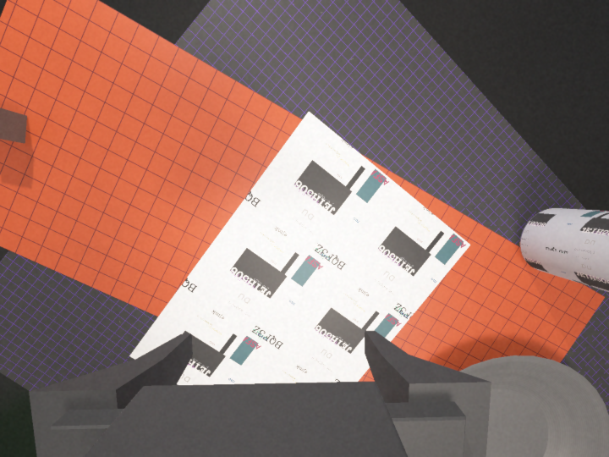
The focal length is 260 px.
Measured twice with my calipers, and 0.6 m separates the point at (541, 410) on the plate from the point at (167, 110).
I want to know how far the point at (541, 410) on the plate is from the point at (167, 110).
0.6 m
